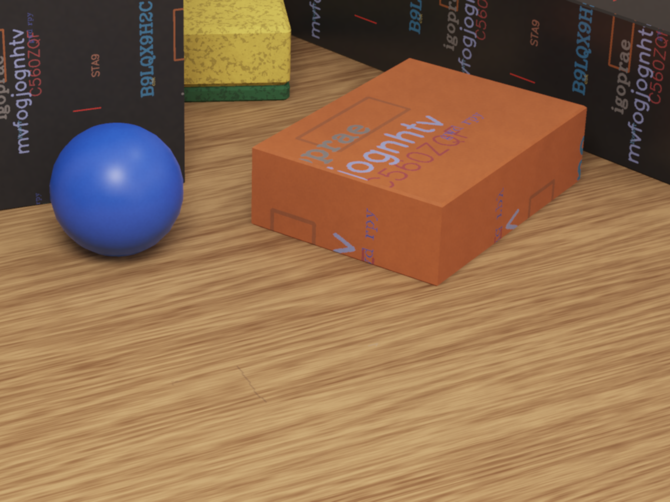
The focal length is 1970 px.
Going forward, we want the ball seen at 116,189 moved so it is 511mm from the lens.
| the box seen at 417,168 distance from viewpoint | 633mm. |
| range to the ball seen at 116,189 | 610mm. |
